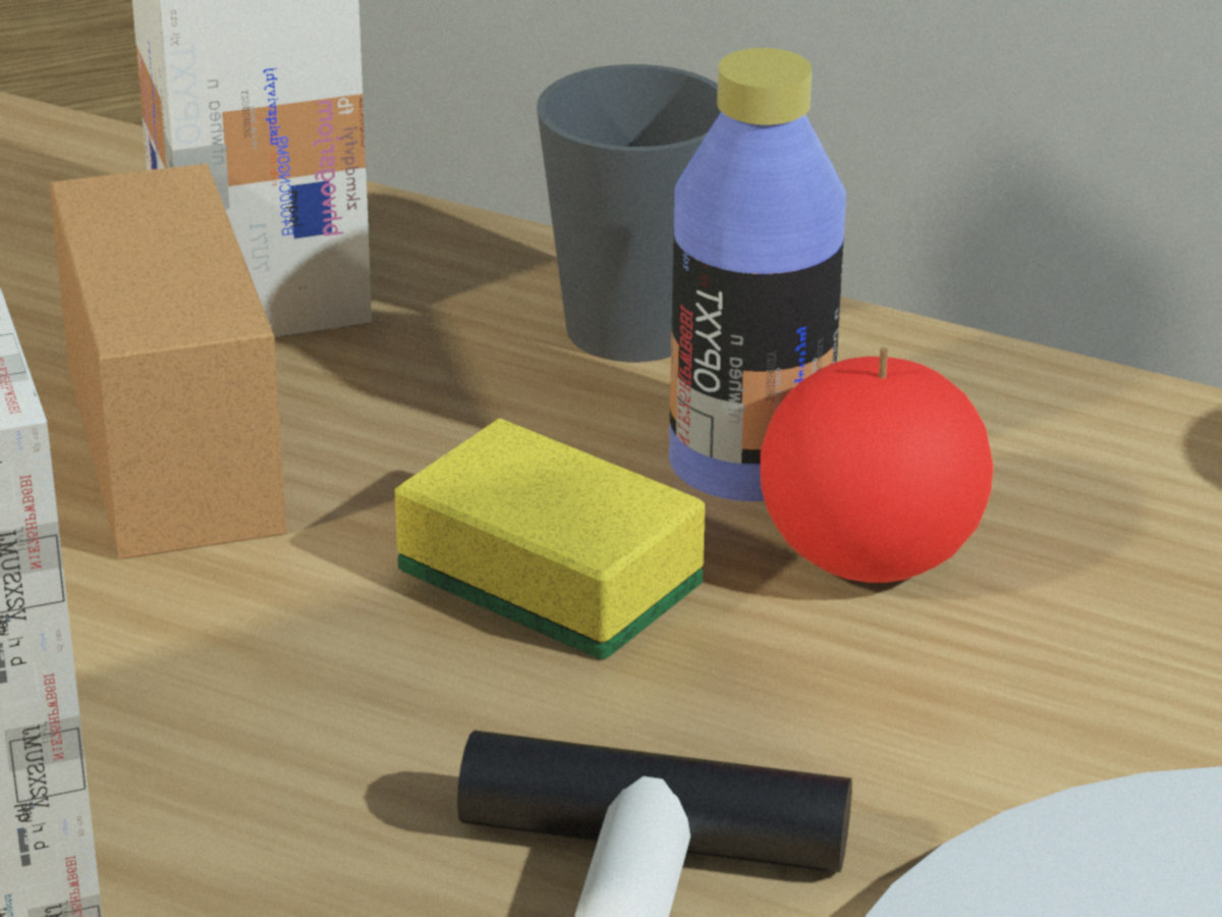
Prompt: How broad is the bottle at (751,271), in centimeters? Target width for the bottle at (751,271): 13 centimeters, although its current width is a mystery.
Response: About 5.5 centimetres.

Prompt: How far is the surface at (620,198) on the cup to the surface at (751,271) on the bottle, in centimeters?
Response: About 9.5 centimetres.

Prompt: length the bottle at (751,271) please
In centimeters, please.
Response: About 15.4 centimetres.

